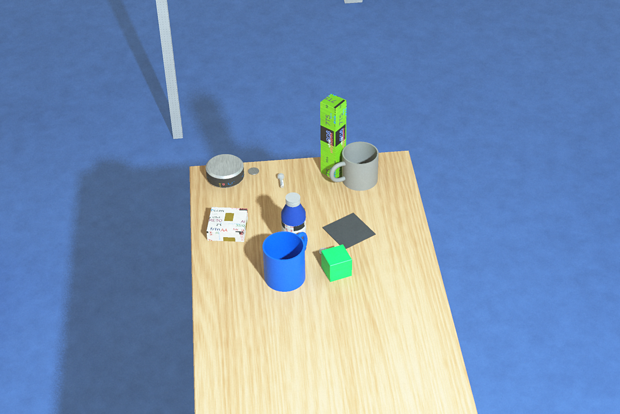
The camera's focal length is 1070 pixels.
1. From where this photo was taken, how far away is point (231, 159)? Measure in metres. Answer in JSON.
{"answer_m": 2.41}
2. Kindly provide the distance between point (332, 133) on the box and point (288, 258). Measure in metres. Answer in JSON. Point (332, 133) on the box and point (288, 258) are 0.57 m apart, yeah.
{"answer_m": 0.57}
